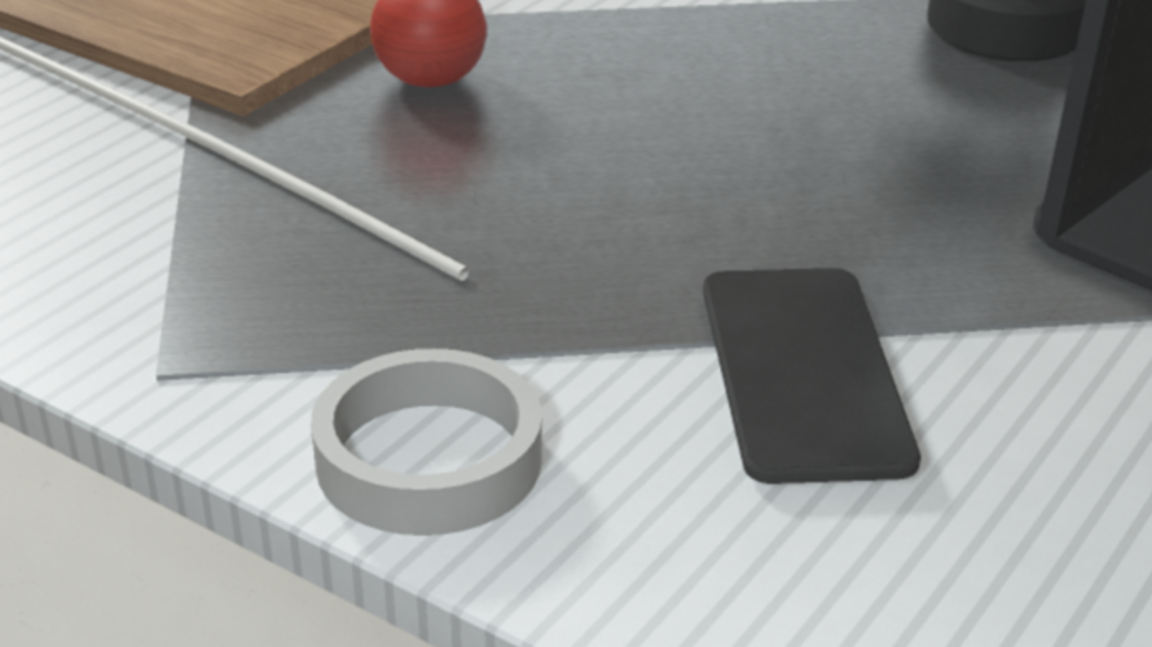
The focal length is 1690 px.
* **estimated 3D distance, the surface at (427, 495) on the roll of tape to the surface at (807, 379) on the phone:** 18.3 centimetres
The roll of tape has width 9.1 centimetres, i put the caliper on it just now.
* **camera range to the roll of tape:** 65.4 centimetres
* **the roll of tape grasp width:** 9.1 centimetres
